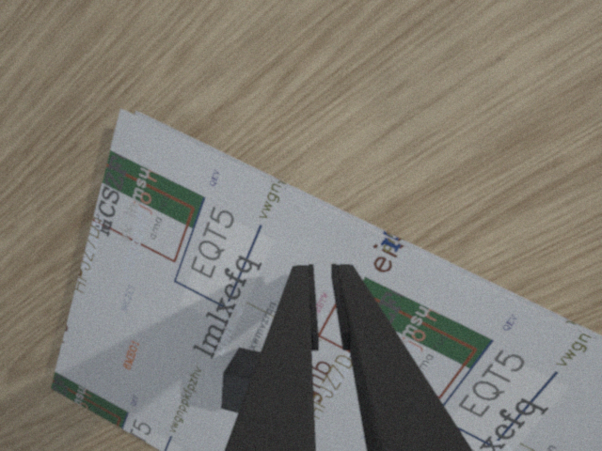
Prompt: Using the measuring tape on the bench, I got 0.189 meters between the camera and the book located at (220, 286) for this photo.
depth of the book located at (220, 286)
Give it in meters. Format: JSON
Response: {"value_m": 0.189}

